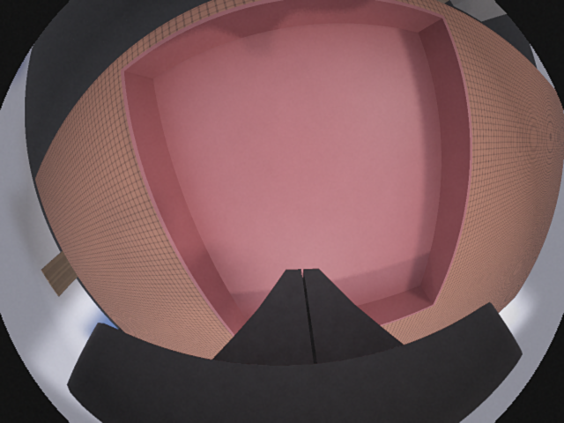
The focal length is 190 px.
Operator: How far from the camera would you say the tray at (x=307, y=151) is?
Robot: 5.5 inches.
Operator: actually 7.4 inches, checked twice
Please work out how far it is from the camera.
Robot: 7.4 inches.
